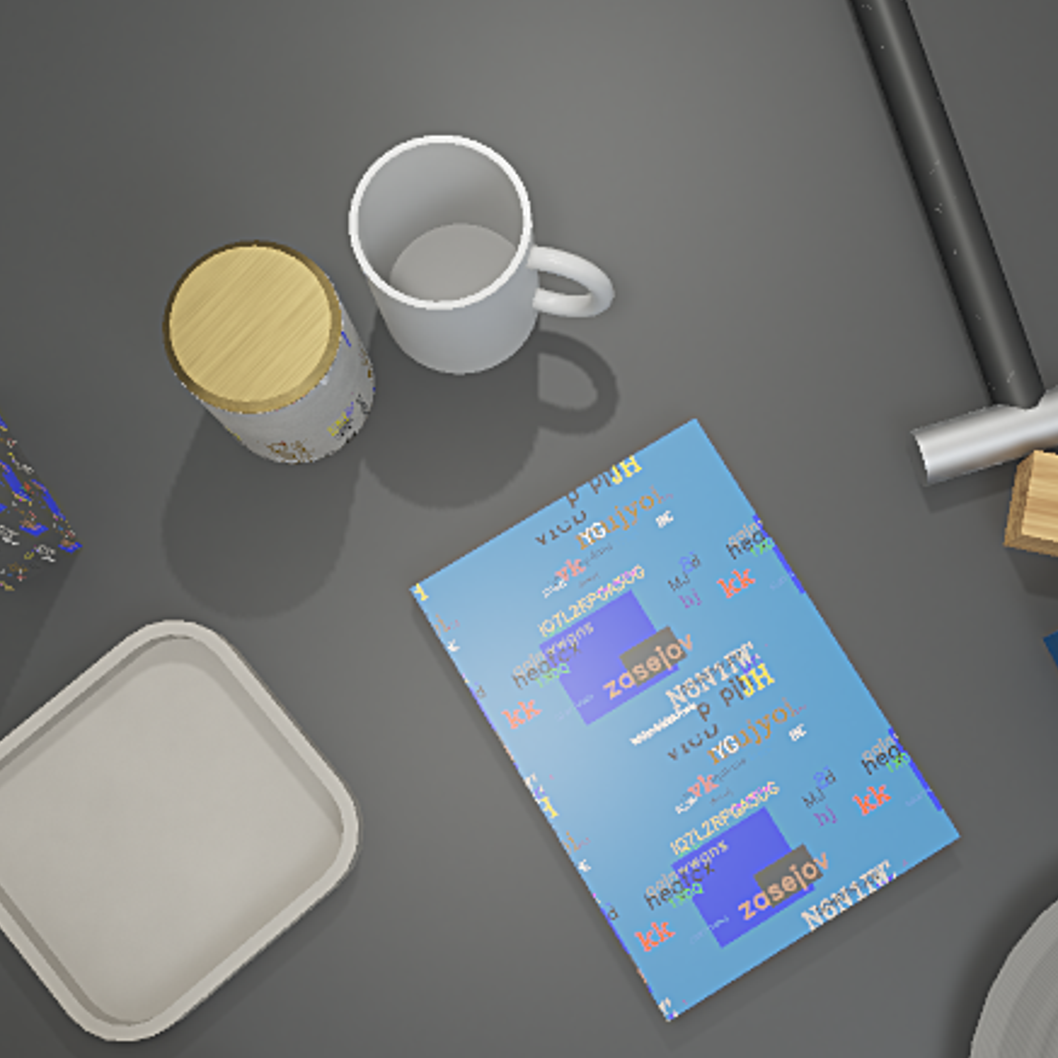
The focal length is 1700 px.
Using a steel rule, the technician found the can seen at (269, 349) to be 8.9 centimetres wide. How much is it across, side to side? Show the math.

True span = 8.9 cm (as stated)
Answer: 8.9 cm
